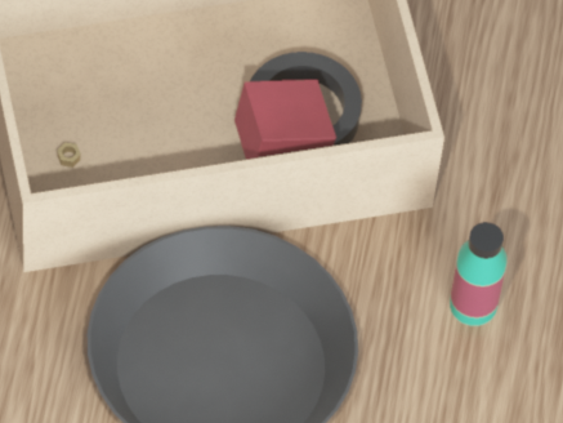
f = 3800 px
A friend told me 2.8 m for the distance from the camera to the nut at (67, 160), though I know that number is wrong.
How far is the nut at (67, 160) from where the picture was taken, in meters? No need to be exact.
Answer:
The depth at the nut at (67, 160) is 3.5 m.
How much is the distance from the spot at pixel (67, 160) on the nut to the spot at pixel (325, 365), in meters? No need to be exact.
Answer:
From the spot at pixel (67, 160) on the nut to the spot at pixel (325, 365) it is 0.3 m.
